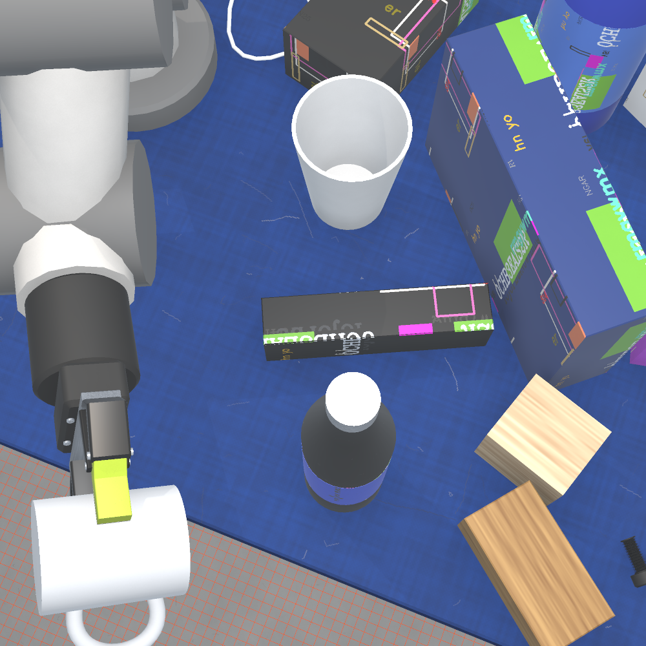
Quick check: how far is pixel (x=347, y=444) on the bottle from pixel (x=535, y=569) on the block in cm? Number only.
20.7
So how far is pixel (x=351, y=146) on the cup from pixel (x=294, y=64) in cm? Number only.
9.3
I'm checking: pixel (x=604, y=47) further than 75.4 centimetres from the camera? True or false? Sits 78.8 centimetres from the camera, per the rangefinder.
True.
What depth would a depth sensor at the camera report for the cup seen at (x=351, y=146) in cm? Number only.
88.5
